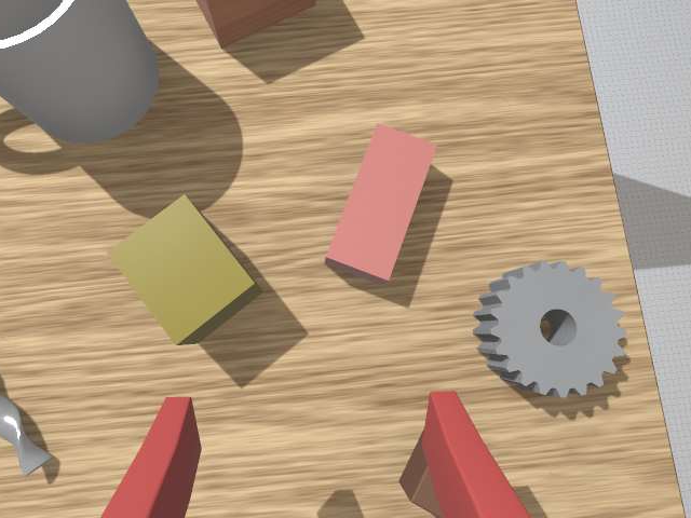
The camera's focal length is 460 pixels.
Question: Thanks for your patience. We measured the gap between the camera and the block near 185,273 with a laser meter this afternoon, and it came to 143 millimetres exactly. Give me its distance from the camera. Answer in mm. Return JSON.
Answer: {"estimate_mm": 143}

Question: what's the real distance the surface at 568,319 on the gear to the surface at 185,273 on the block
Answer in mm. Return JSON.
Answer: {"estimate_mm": 131}

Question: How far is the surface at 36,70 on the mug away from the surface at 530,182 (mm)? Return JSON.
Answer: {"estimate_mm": 176}

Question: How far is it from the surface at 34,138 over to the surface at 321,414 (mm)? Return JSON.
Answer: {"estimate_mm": 156}

